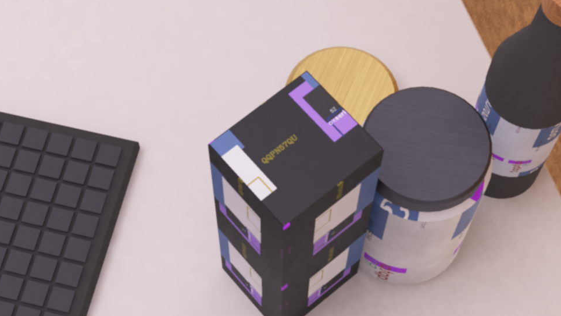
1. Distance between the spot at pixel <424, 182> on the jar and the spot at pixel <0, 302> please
about 0.31 m
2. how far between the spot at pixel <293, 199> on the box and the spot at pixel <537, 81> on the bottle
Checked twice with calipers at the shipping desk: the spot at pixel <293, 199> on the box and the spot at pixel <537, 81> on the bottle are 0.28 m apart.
0.28 m
